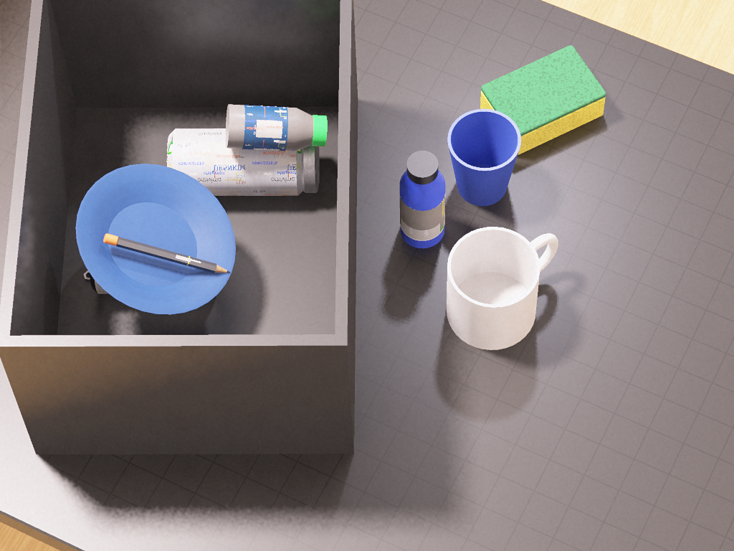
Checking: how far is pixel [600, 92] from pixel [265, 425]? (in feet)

1.6 ft

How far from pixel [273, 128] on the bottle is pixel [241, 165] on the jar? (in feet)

0.2 ft

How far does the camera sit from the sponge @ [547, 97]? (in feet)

7.2 ft

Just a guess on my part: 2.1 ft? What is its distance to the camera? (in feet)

7.2 ft

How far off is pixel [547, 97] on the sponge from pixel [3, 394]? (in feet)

2 ft

